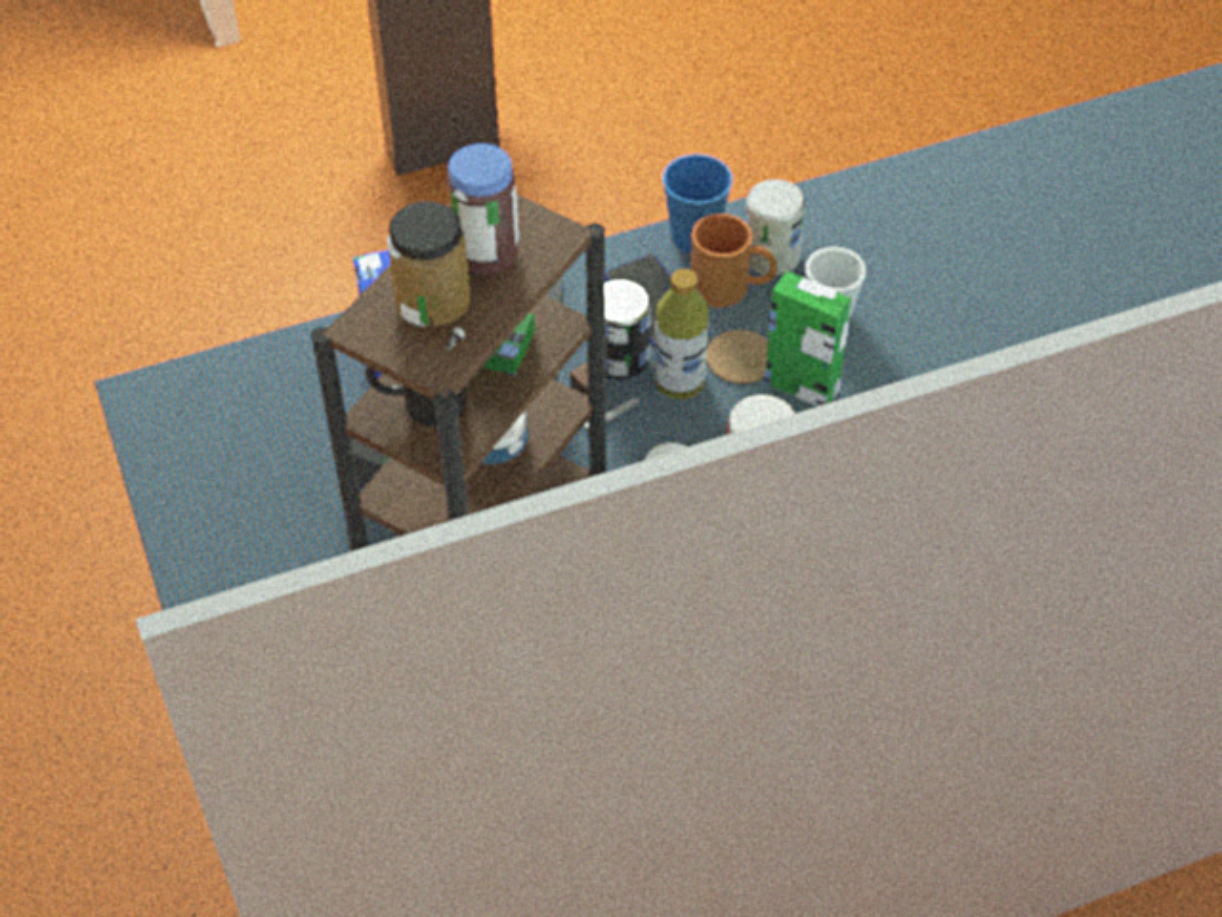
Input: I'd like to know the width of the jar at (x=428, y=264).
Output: Roughly 0.07 m.
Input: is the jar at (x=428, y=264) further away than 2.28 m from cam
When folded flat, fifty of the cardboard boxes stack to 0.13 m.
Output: No.
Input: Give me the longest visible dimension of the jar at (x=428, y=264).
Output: Roughly 0.12 m.
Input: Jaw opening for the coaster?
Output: Roughly 0.07 m.
